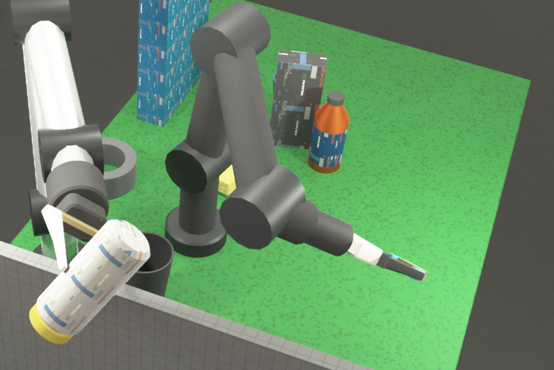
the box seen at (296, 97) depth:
70in
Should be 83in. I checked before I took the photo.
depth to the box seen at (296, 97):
83in
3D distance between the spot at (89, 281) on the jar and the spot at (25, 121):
98in
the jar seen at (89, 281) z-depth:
50in
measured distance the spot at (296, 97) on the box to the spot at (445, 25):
100in
